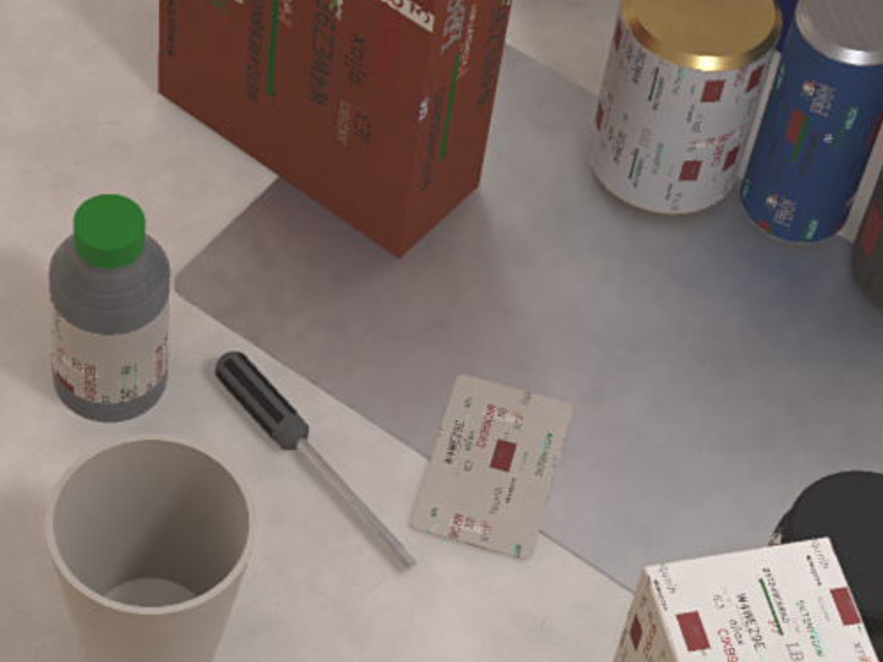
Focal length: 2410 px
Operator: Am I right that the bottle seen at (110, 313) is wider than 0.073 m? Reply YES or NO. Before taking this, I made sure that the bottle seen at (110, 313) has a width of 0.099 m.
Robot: YES
